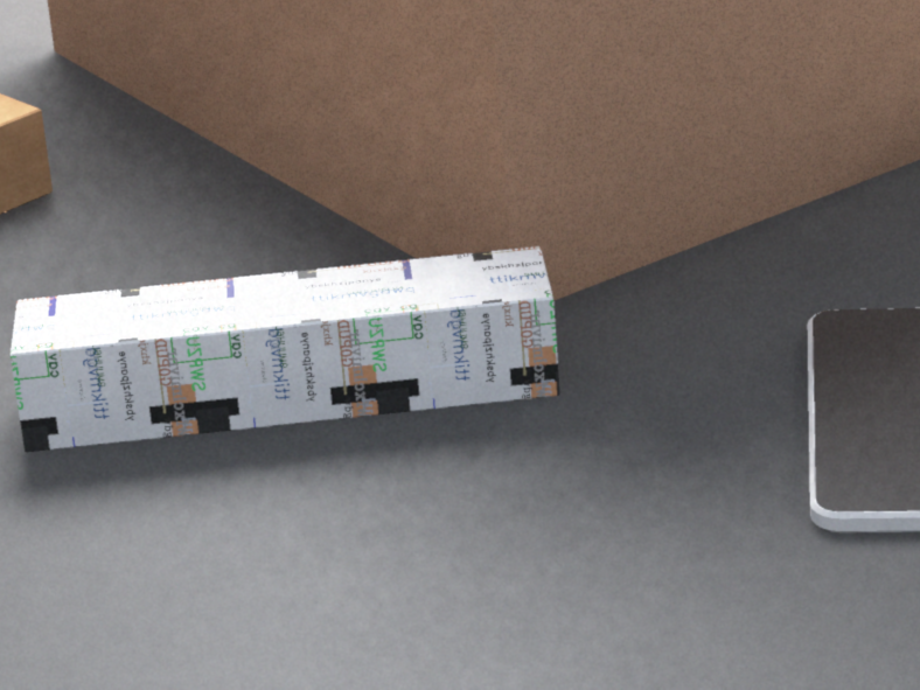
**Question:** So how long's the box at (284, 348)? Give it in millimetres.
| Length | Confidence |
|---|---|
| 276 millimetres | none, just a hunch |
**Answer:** 202 millimetres.

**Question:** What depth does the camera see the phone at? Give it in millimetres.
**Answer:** 1073 millimetres.

